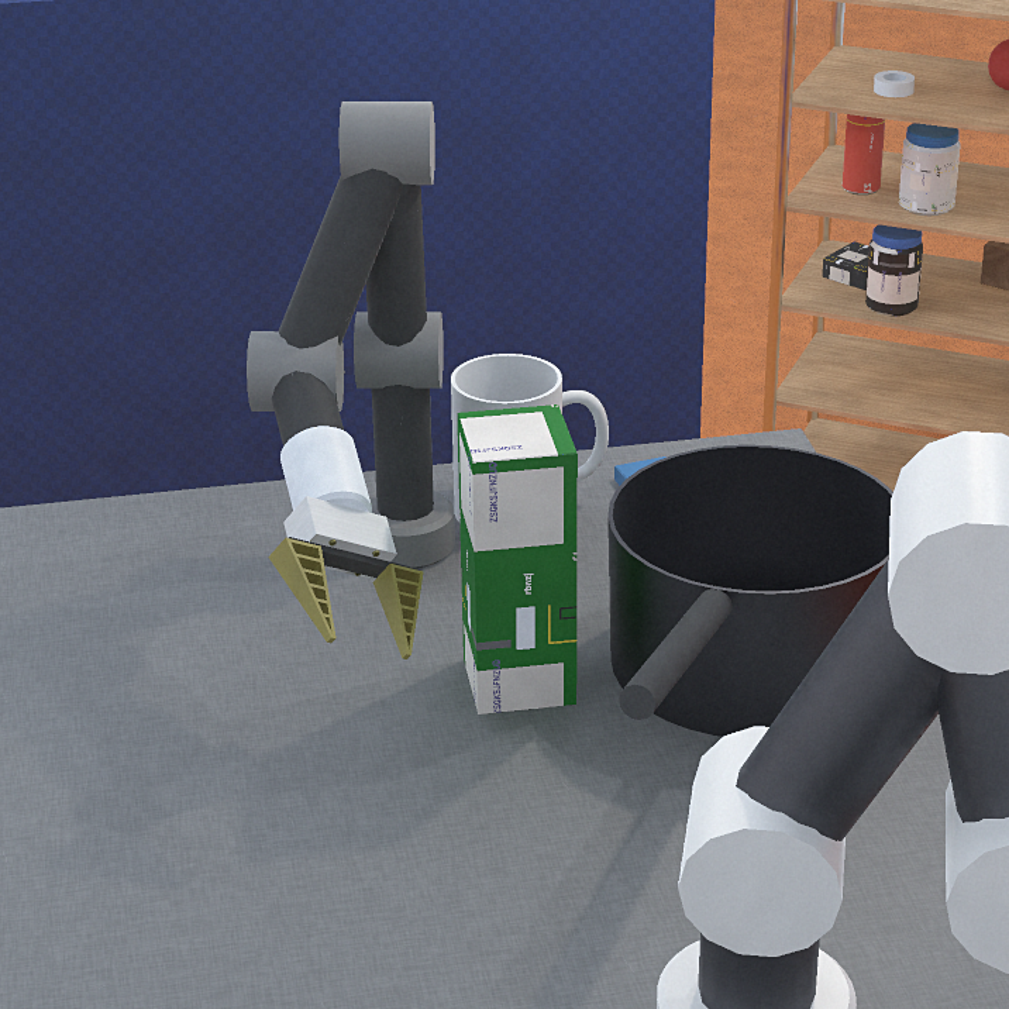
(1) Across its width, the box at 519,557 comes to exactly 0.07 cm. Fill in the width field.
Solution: 0.07 cm can't be right. It looks like about 0.07 meters.
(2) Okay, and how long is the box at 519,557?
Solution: roughly 0.2 meters
